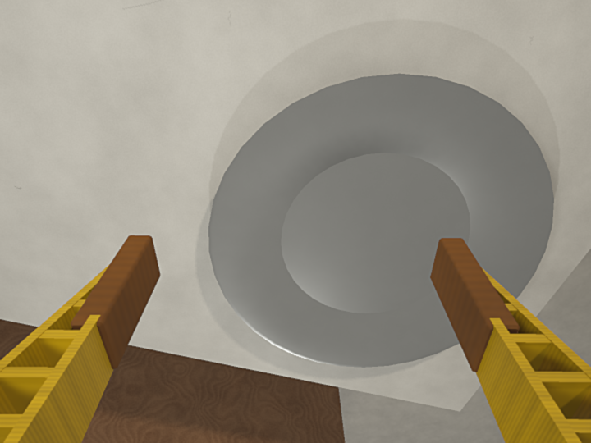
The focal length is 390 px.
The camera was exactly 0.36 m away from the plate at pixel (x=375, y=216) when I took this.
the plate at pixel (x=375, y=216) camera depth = 0.36 m
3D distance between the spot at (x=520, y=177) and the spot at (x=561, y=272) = 0.139 m
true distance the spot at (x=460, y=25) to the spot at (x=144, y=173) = 0.278 m
